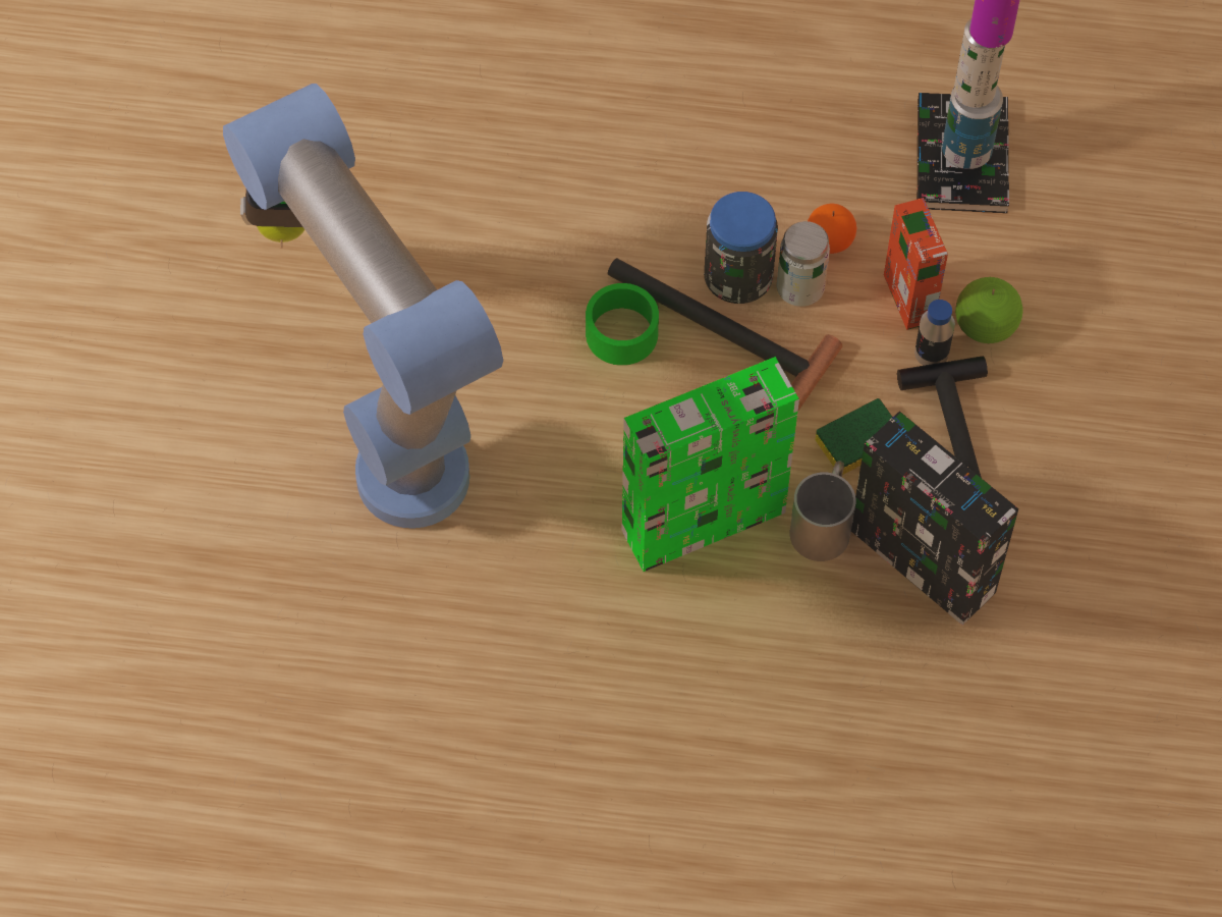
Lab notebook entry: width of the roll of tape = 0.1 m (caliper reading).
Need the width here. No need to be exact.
0.1 m

